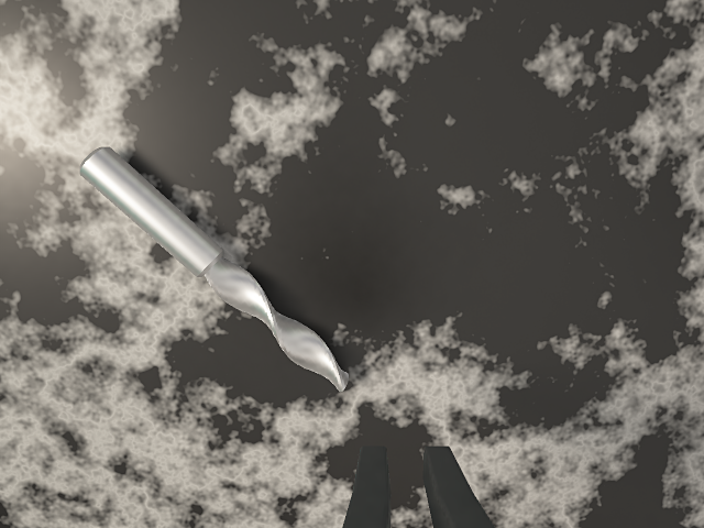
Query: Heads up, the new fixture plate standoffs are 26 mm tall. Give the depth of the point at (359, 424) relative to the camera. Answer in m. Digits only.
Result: 0.182
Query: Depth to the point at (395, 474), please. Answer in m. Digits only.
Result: 0.187
